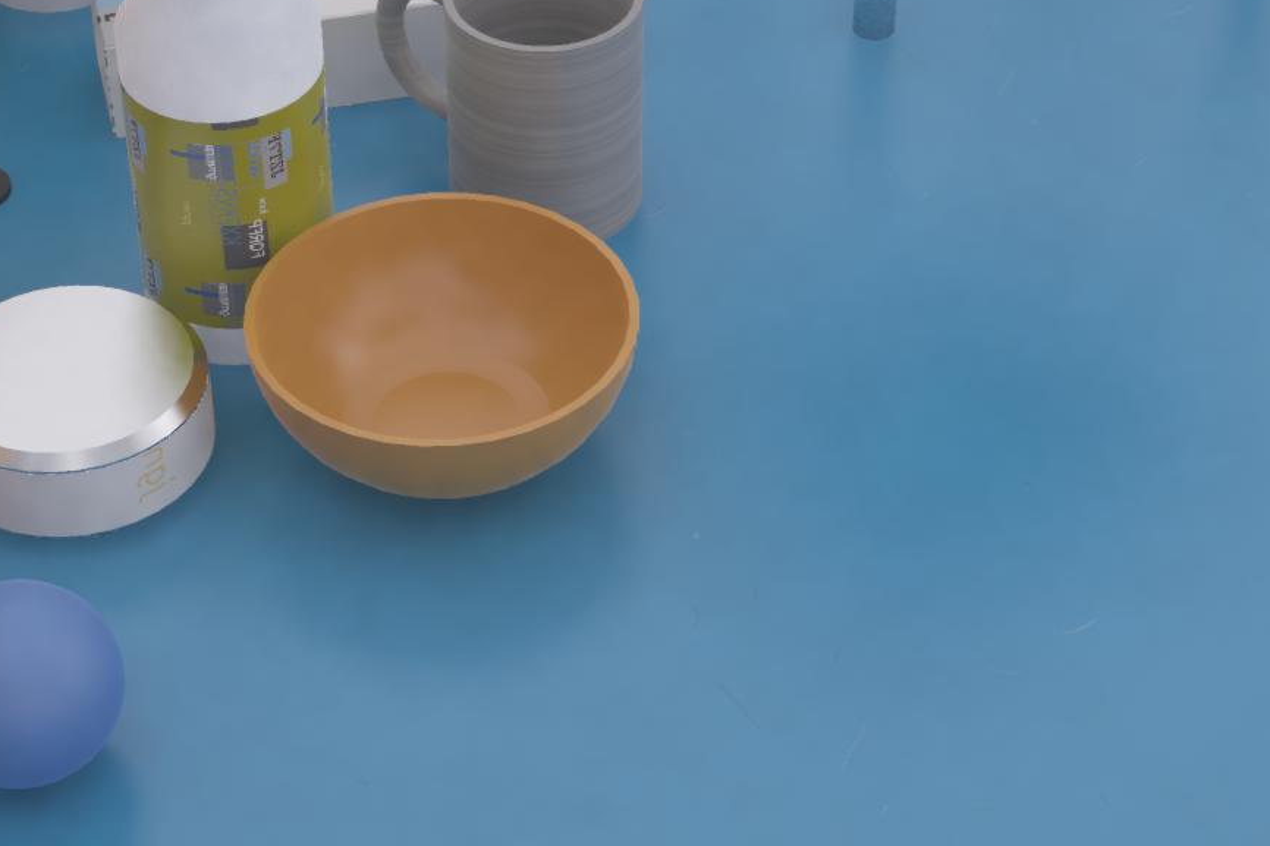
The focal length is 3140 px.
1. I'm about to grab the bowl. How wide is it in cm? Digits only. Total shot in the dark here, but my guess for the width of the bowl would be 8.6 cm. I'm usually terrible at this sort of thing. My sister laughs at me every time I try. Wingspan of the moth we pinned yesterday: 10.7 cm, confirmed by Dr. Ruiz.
11.6
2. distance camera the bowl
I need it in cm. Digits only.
99.9
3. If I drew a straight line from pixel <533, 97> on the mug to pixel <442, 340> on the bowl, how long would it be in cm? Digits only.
8.3
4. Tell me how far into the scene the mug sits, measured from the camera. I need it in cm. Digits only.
100.5
